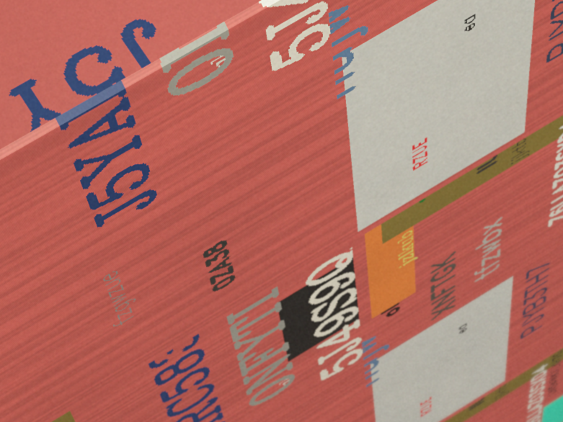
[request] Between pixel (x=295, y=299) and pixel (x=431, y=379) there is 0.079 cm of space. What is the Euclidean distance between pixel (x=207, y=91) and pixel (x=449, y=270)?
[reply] Roughly 0.11 m.
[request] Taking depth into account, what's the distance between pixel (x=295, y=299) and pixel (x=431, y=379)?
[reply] Roughly 0.079 m. The 0.079 cm figure must have the wrong number or unit.
